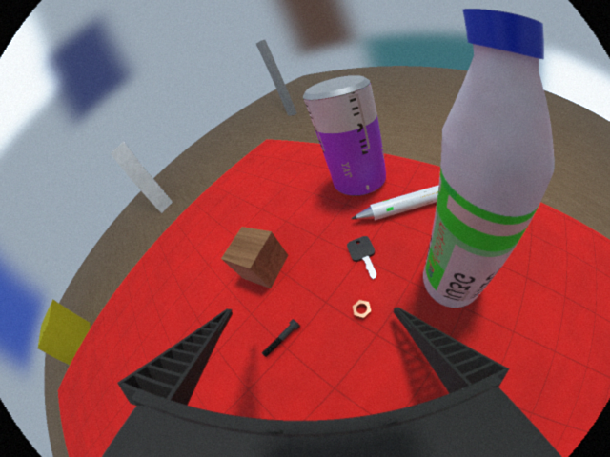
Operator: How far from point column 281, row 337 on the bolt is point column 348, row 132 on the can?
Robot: 7.2 in
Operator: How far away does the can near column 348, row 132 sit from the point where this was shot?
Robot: 7 in
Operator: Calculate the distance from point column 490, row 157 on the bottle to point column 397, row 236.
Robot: 5.7 in
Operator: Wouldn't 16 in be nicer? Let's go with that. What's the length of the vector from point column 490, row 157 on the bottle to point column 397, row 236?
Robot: 5.7 in
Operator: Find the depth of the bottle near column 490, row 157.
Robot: 2 in
